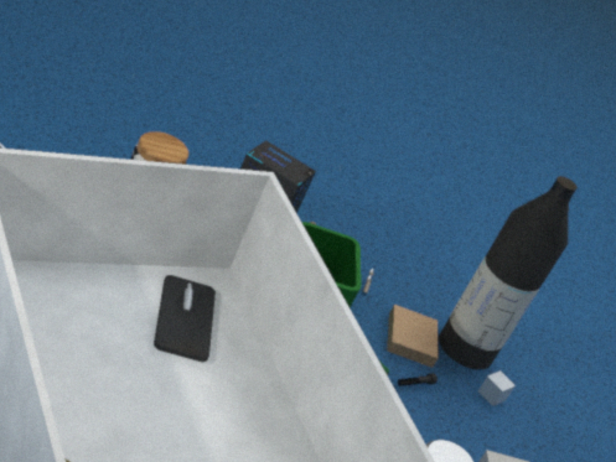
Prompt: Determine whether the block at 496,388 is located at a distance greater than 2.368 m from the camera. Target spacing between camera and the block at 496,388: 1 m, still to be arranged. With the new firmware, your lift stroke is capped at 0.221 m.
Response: no

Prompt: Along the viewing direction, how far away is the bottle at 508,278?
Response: Estimated at 1.515 m.

